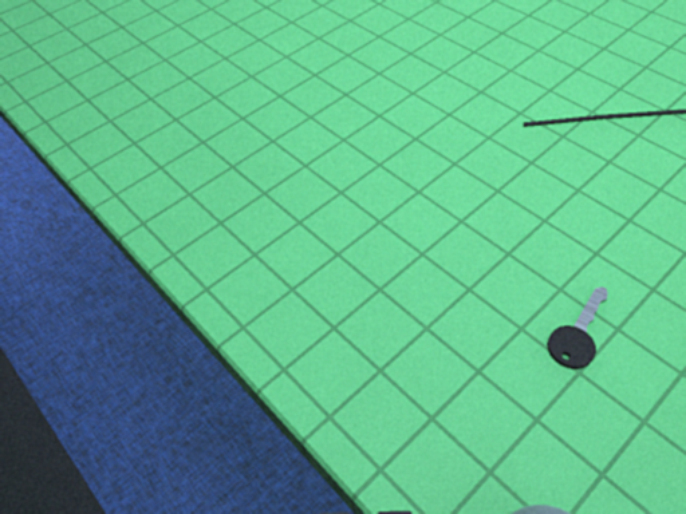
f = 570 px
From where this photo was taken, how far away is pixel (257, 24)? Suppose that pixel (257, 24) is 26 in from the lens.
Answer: 26 in
